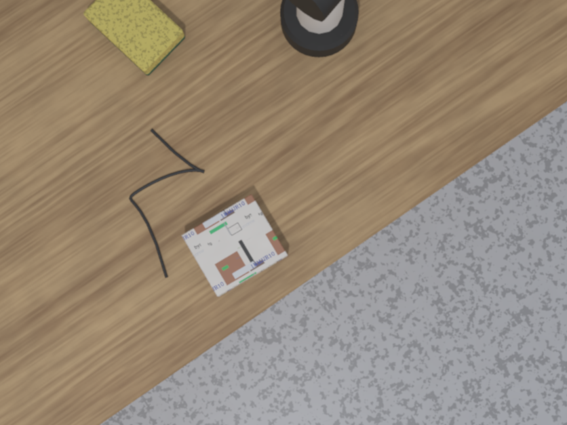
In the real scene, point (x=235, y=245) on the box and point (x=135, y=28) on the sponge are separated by 25 centimeters, point to point.
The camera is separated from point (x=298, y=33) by 94 centimeters.
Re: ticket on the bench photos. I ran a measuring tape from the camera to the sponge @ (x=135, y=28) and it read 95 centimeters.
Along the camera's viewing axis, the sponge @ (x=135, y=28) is 95 centimeters out.
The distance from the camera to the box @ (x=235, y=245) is 92 centimeters.
